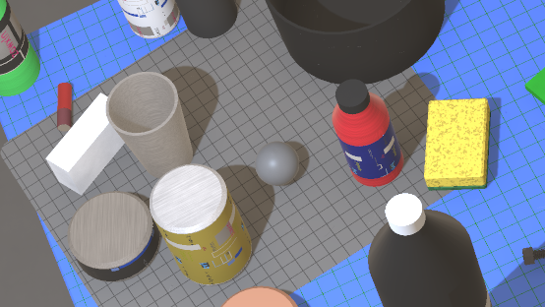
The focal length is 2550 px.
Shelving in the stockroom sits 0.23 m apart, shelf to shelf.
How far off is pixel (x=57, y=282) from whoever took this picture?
3.52 m.
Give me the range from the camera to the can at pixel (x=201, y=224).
2.33 m.
